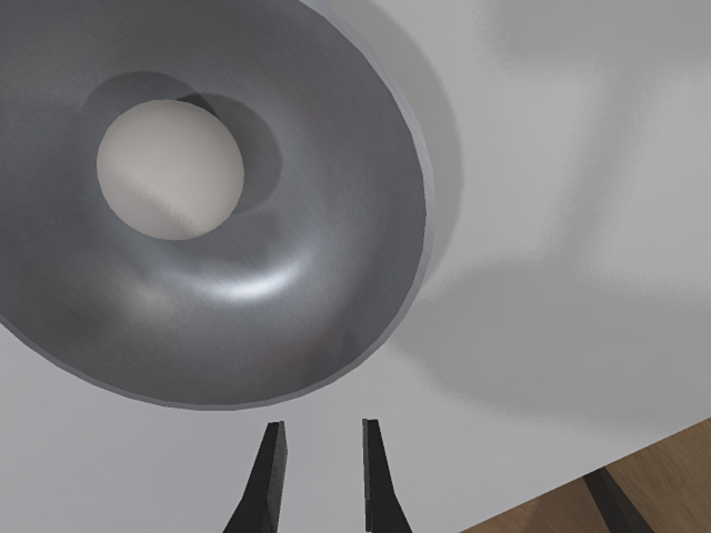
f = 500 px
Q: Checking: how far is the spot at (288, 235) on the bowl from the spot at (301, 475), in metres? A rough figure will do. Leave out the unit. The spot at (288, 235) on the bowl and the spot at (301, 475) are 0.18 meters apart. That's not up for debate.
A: 0.18
